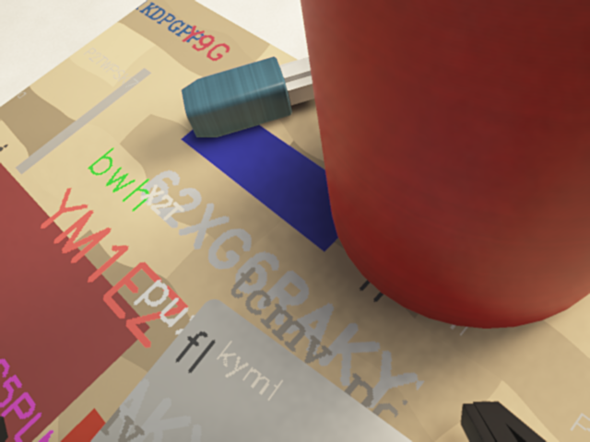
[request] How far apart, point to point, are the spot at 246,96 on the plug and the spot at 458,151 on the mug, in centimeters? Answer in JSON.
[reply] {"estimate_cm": 9.4}
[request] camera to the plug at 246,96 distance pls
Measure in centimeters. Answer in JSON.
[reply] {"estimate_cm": 14.5}
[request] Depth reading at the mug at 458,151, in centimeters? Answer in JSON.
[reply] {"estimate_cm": 6.3}
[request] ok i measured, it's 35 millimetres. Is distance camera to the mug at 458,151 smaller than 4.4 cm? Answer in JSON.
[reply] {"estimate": true}
